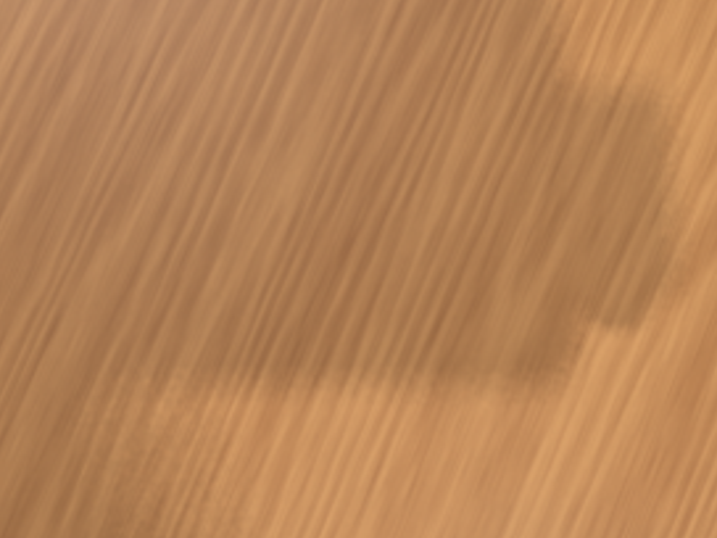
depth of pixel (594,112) 168 mm
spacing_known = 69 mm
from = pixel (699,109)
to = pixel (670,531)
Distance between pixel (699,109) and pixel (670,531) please 69 mm
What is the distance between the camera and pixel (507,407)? 172 mm
